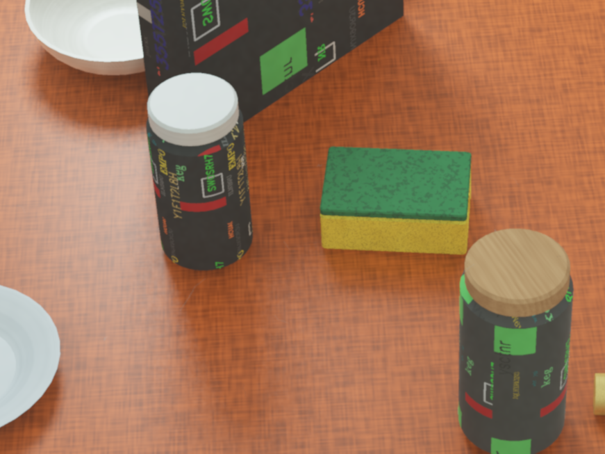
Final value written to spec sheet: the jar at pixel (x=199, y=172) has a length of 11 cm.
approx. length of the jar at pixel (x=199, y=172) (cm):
11
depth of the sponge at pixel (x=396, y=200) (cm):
112
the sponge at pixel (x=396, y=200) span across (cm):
8
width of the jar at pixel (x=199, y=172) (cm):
5
